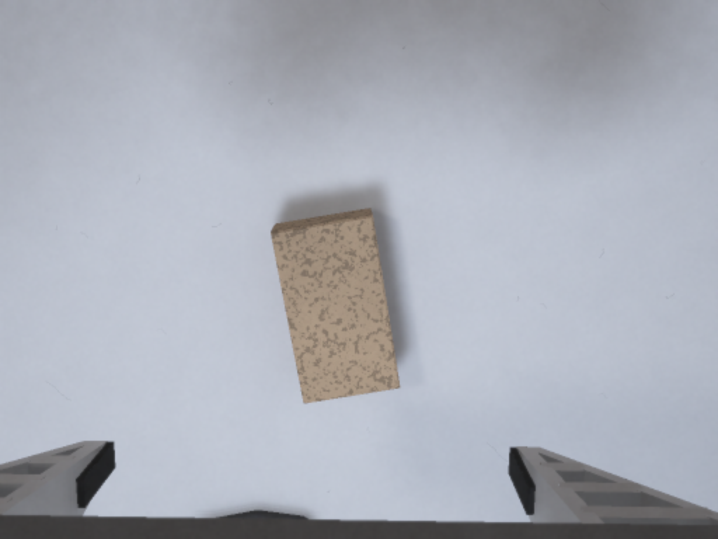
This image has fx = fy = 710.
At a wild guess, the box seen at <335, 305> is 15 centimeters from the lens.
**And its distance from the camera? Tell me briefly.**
The box seen at <335, 305> sits 26 centimeters from the camera.

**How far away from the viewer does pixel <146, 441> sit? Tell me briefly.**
The camera depth at pixel <146, 441> is 29.2 centimeters.

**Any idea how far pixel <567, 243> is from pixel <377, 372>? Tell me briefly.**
From pixel <567, 243> to pixel <377, 372> it is 9 centimeters.

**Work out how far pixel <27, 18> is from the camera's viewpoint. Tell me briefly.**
The camera sees pixel <27, 18> at a depth of 25.5 centimeters.

